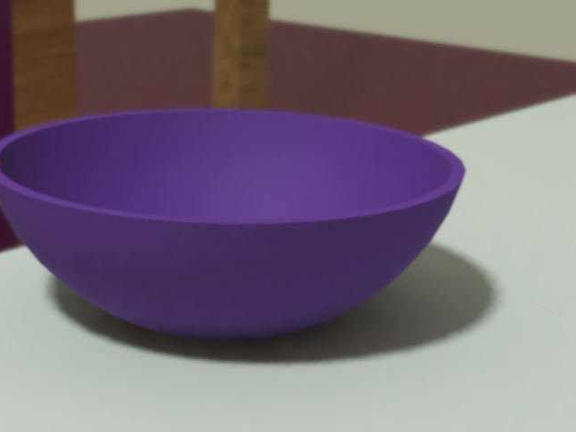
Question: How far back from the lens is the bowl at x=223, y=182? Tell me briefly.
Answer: 0.349 m from the camera.

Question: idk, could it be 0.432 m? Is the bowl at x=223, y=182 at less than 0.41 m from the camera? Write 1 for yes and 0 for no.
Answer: 1

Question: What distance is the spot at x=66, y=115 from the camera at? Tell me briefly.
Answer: That's 2.706 m.

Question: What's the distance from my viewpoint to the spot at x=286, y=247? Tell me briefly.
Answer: About 0.256 m.

